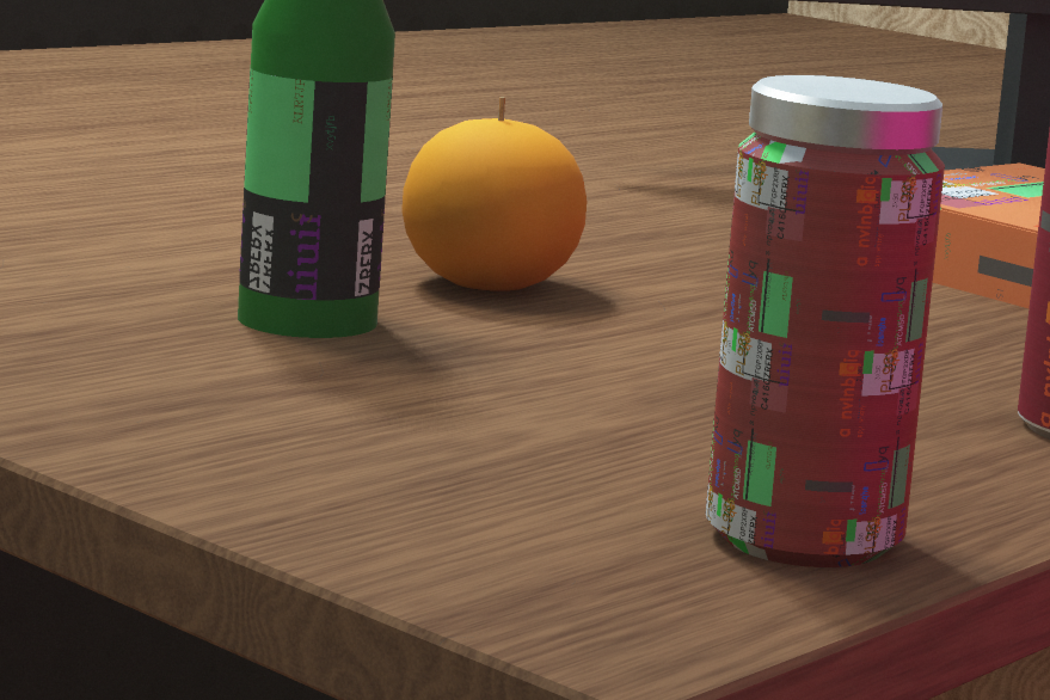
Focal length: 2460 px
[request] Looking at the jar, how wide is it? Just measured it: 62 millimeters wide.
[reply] In reality, the jar is 62 millimeters wide.
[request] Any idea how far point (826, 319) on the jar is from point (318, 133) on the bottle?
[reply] Going straight from point (826, 319) on the jar to point (318, 133) on the bottle covers 303 millimeters.
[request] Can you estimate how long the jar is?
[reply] The longest visible dimension of the jar is 150 millimeters.
